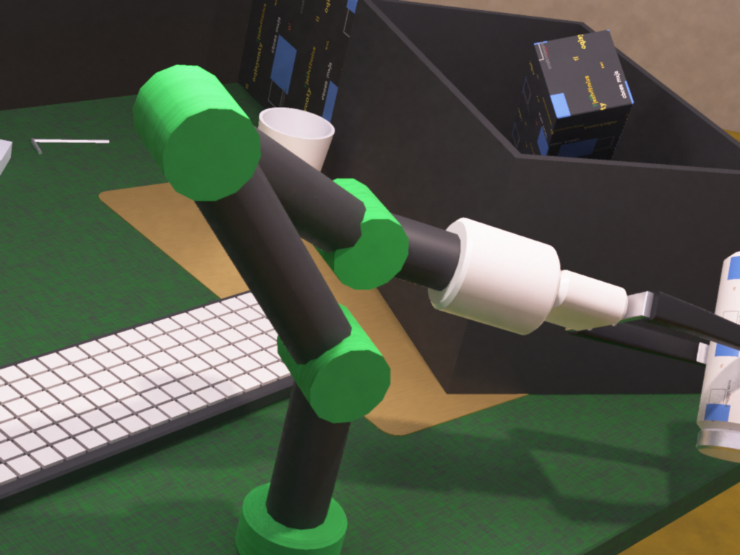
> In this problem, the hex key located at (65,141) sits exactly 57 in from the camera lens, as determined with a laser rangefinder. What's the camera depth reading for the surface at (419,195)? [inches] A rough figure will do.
48 in.
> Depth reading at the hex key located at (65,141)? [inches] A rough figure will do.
57 in.
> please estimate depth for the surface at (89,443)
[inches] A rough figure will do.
38 in.
